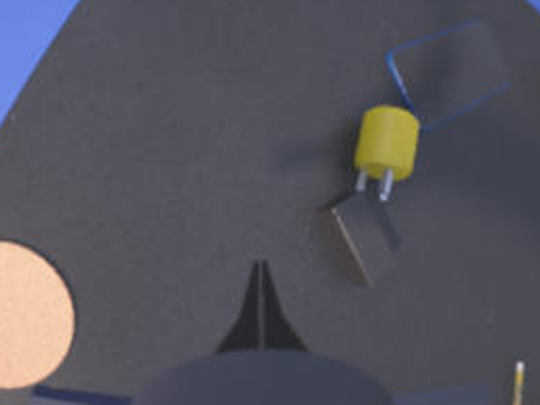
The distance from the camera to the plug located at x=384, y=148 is 32.6 cm.
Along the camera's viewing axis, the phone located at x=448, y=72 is 40.4 cm out.
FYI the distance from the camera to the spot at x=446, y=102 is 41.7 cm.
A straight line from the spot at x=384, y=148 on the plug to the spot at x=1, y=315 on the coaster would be 28.9 cm long.
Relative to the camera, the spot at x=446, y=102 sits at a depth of 41.7 cm.
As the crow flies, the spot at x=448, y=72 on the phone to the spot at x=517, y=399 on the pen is 35.5 cm.
